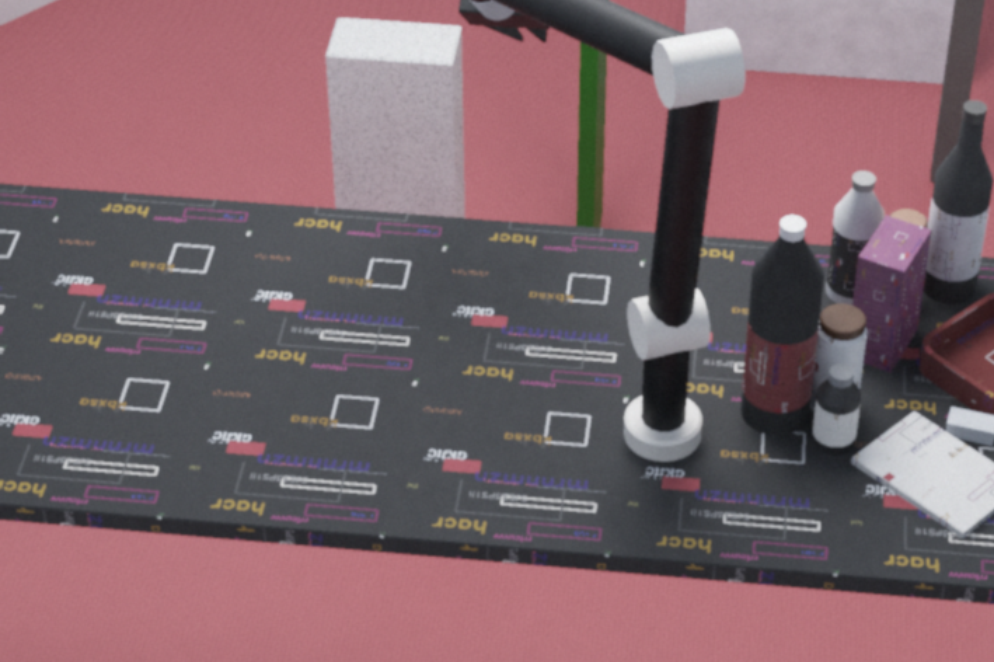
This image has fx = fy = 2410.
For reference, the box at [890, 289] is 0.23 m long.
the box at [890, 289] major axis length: 0.23 m
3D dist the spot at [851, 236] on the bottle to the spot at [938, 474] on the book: 0.42 m
